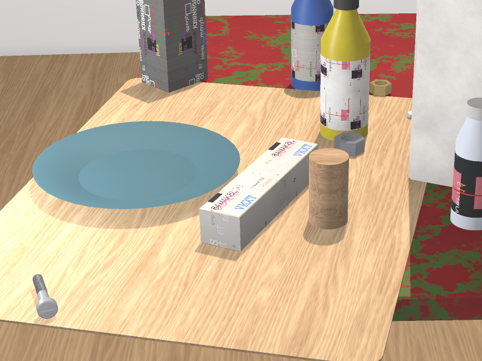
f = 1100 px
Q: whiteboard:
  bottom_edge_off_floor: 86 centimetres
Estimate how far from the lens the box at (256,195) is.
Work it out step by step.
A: Physical span ≈ 5.9 cm
Edge pixels: (240, 173), (279, 213)
Span in the image = sqrt((279 - 240)^2 + (213 - 173)^2) = 56 px
Depth = focal length * physical span / span in the image = 1100 * 5.9 / 56 = 115.9 cm
